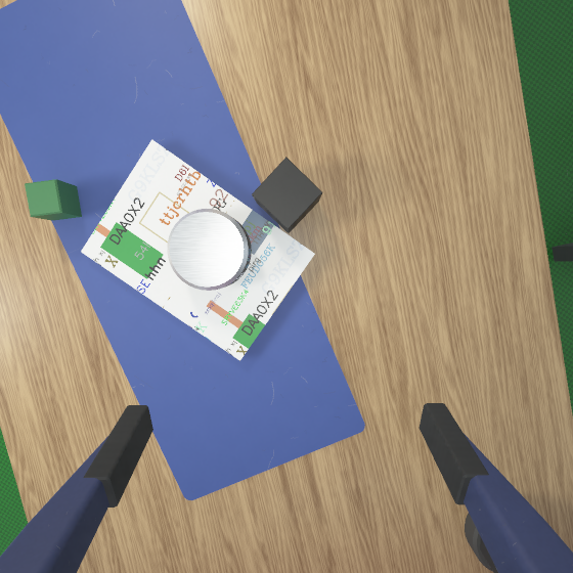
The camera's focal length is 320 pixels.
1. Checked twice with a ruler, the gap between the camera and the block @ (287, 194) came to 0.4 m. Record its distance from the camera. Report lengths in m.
0.4 meters
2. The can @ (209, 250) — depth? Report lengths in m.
0.411 meters
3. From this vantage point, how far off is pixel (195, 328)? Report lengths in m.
0.463 meters
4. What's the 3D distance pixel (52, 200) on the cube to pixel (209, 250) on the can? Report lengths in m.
0.219 meters
